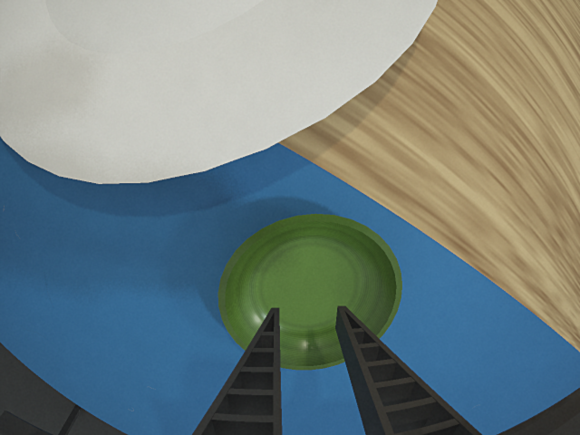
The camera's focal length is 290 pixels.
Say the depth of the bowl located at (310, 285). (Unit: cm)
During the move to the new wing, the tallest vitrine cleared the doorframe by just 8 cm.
13.2 cm
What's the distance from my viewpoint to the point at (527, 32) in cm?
10.1 cm
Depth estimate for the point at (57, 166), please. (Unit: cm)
9.3 cm
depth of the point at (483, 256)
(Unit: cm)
13.7 cm
